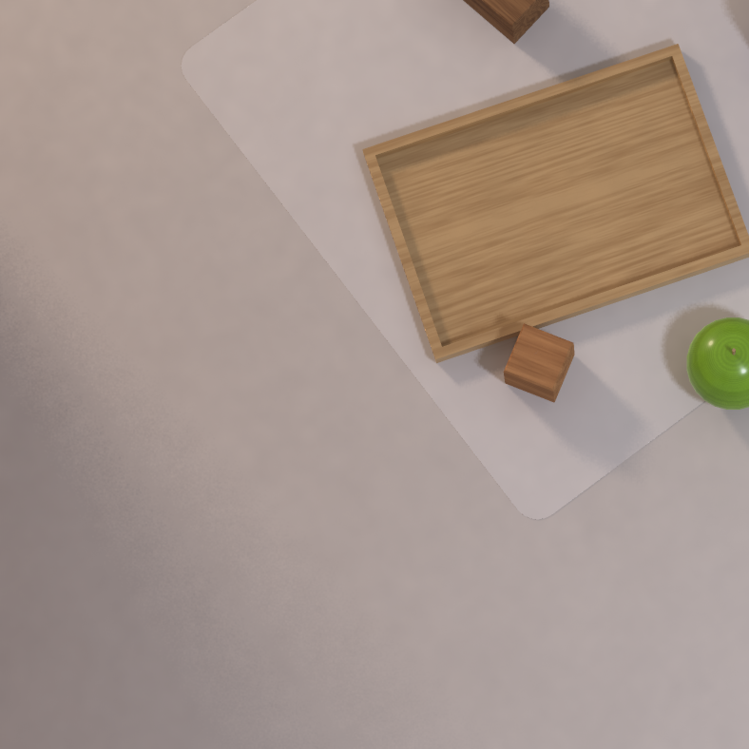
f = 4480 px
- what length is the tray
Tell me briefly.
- 0.25 meters.
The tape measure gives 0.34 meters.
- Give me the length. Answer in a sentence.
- It's 0.34 meters long.
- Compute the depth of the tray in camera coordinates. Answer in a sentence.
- It's 4.56 meters away.
